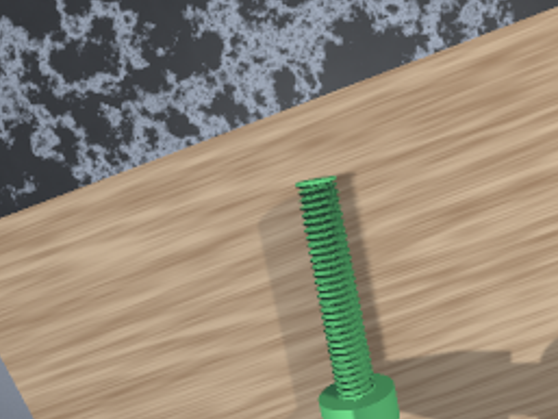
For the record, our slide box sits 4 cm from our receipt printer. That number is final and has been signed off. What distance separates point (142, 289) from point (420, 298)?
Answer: Around 8.6 cm.
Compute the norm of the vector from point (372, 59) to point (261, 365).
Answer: Just about 79.8 cm.
